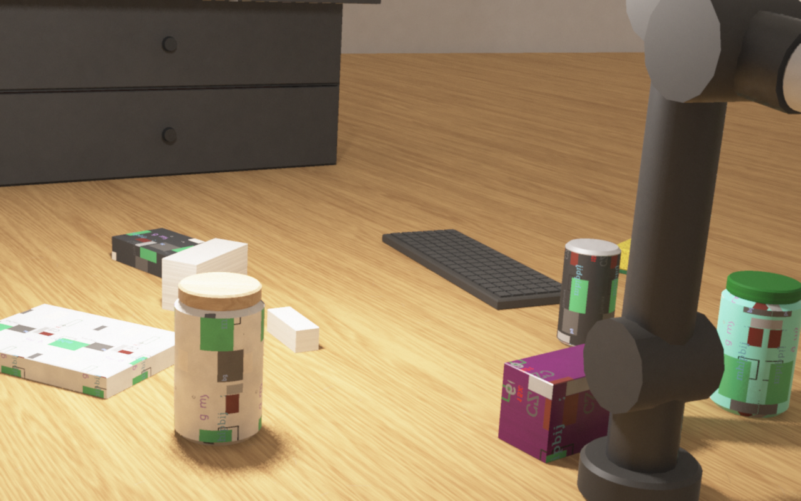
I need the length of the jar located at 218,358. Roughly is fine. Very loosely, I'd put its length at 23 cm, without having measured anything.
Along its longest axis, the jar located at 218,358 measures 16 cm.
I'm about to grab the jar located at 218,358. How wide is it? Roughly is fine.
The jar located at 218,358 has a width of 8 cm.
